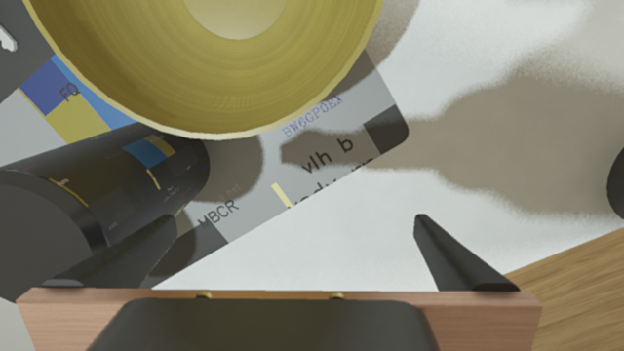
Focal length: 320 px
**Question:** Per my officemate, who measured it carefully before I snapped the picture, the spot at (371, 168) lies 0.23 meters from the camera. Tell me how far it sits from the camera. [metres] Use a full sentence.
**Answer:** The distance between the lens and the spot at (371, 168) is 0.23 meters.

